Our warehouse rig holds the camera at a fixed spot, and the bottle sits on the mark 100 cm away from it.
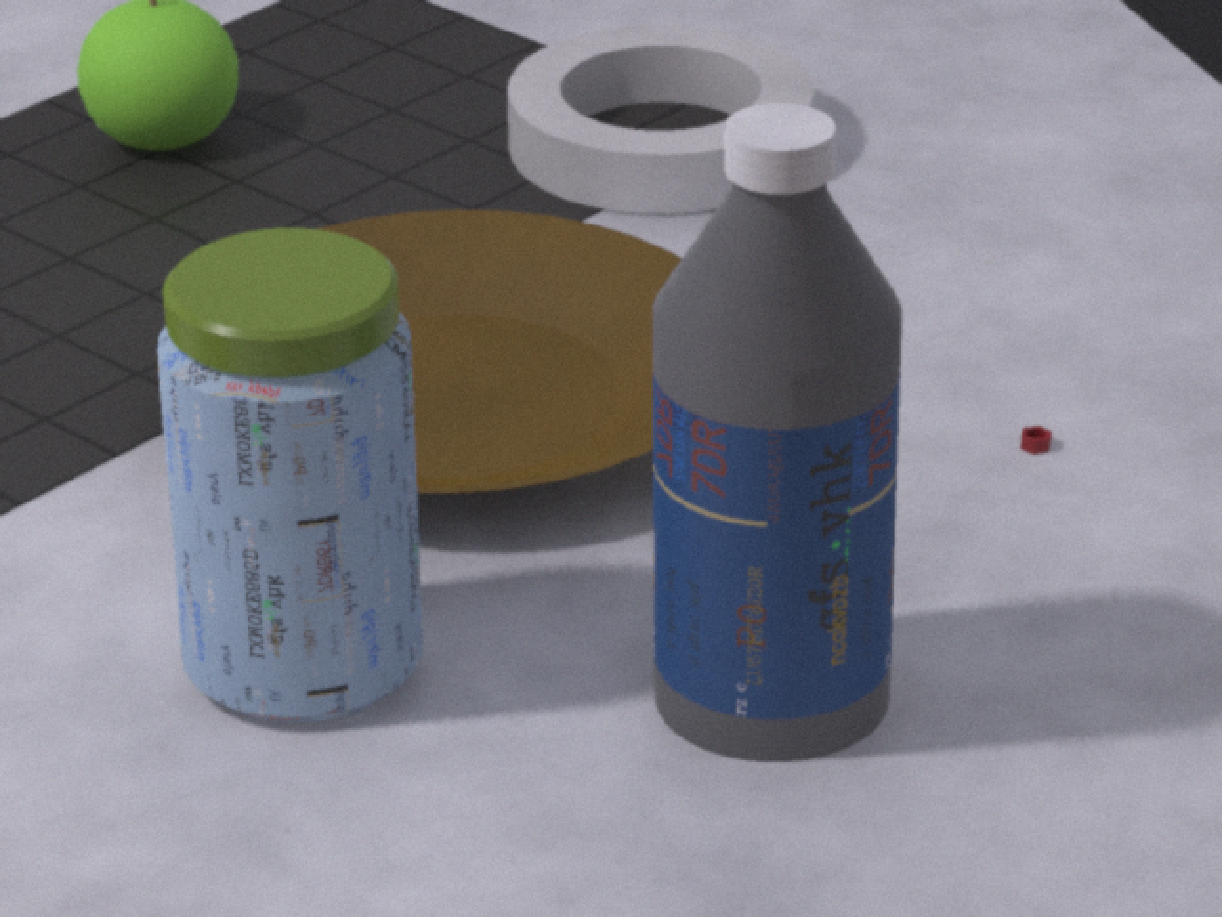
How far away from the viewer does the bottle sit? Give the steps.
Distance from the camera = 100.0 cm (given)
So the depth is 100.0 cm.
